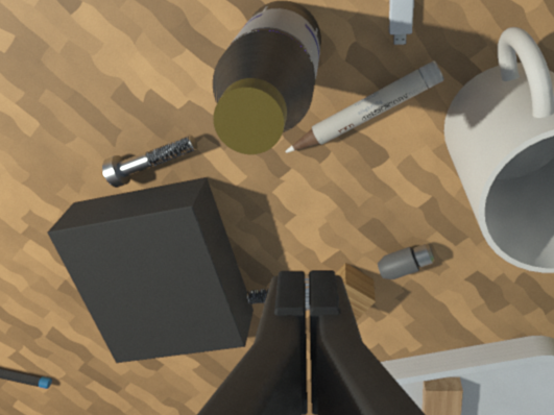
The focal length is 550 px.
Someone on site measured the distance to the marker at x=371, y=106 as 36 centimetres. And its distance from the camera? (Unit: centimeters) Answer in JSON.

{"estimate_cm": 36}

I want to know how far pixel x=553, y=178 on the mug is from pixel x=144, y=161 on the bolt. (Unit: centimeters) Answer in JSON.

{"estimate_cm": 28.2}

